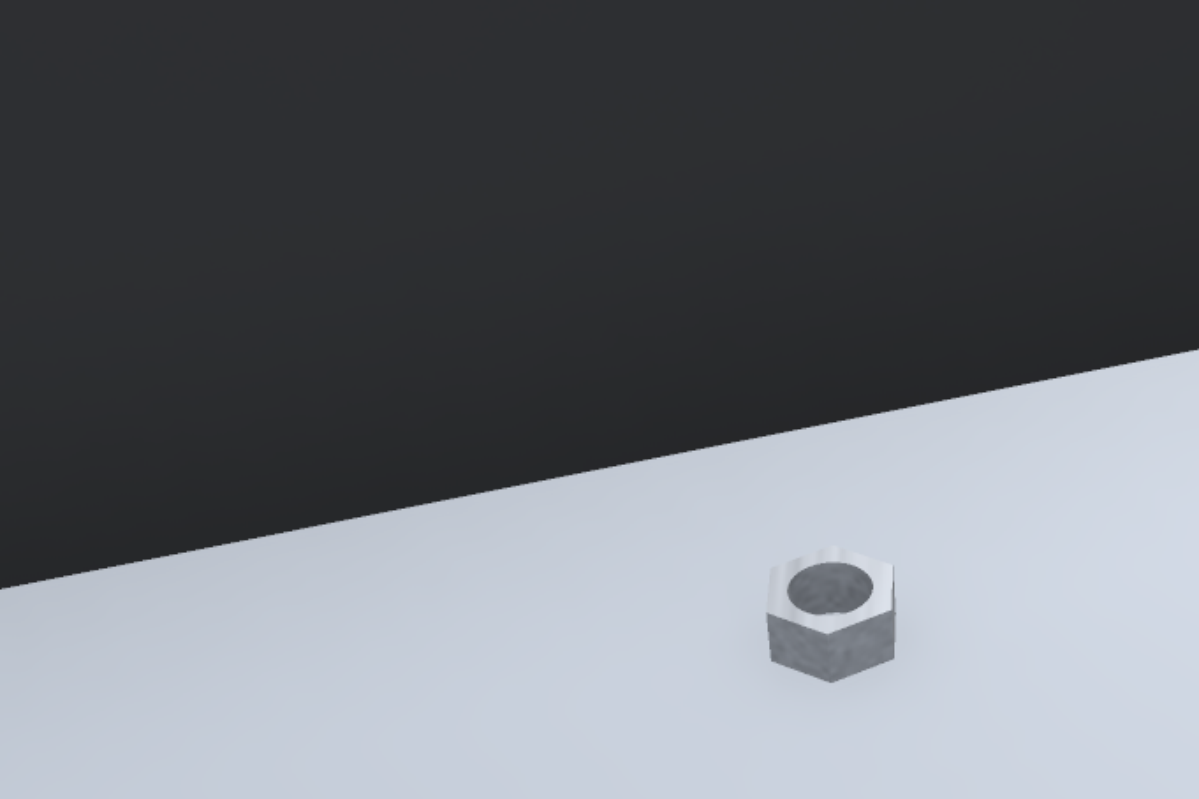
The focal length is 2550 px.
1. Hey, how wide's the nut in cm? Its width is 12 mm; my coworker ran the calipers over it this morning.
1.2 centimetres
